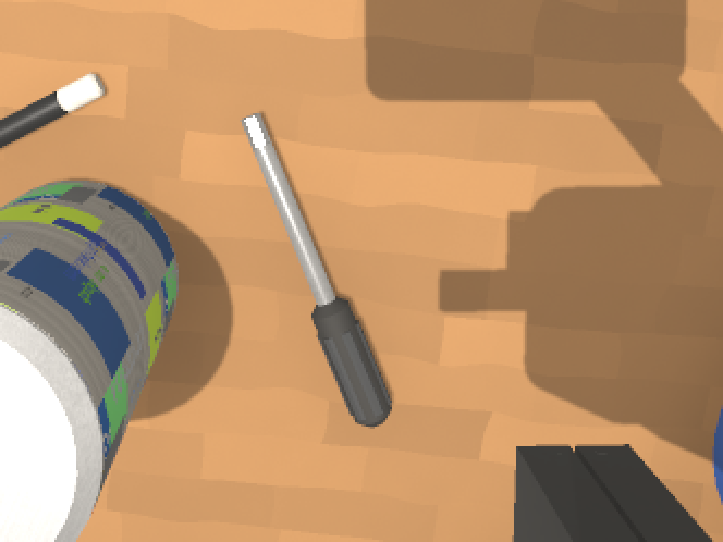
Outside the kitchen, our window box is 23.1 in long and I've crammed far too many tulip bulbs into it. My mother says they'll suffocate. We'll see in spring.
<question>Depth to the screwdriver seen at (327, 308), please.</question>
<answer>10.6 in</answer>
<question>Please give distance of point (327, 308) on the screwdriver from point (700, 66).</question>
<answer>5.5 in</answer>
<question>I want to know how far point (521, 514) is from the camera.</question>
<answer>3.7 in</answer>
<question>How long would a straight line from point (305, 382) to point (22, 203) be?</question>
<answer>4.5 in</answer>
